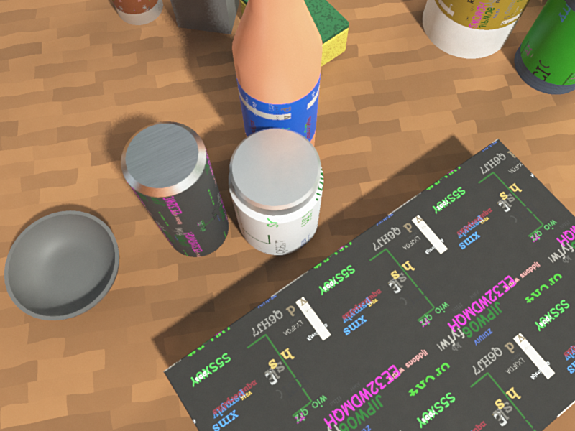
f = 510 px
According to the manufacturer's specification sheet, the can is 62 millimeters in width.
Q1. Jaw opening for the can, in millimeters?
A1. The stated value is 62 millimeters.

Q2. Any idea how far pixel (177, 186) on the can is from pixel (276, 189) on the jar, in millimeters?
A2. It comes to 84 millimeters.

